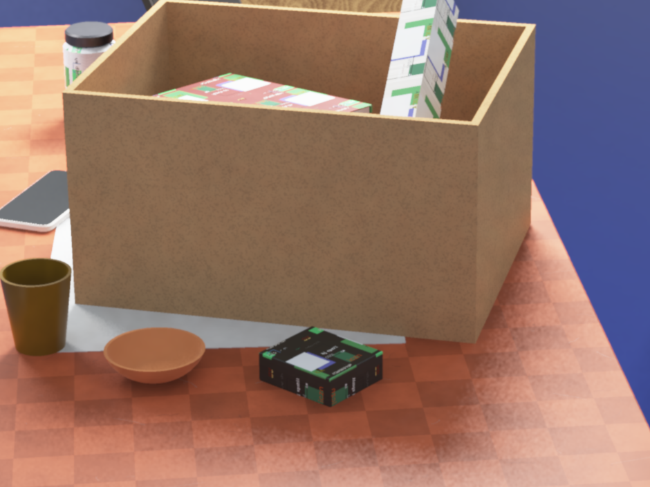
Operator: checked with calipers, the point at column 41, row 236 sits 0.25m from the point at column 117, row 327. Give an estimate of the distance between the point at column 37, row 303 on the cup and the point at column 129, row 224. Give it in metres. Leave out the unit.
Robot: 0.14
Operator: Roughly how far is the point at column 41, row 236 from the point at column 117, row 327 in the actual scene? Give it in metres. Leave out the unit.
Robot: 0.25
